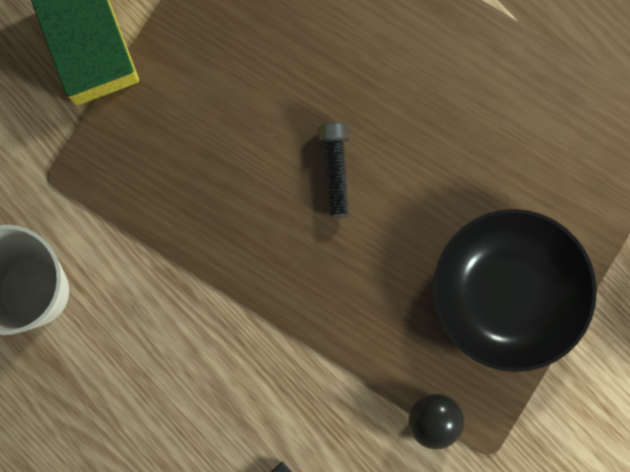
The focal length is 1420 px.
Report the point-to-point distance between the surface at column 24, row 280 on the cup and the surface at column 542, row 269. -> ~41 centimeters
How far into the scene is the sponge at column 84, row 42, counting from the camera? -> ~111.2 centimeters
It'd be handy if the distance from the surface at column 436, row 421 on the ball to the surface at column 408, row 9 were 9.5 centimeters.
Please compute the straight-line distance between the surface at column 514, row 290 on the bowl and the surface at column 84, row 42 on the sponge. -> ~39 centimeters
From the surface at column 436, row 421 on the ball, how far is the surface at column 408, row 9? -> ~33.5 centimeters
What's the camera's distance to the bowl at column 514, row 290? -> ~111.7 centimeters
